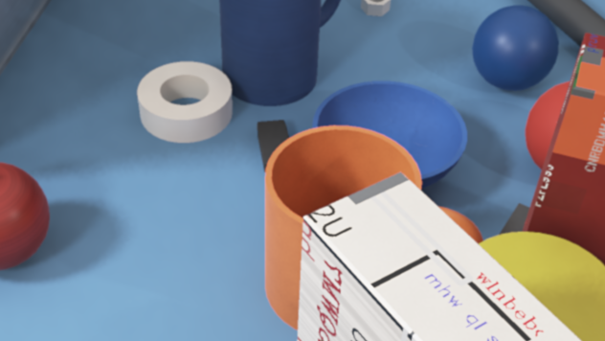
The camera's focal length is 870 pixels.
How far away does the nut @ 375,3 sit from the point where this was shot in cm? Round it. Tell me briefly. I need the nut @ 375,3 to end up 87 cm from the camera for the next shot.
Depth: 65 cm.
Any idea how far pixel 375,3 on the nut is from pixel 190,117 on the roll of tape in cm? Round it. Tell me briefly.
It's about 20 cm.
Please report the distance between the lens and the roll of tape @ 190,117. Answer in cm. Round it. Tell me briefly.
Estimated at 54 cm.
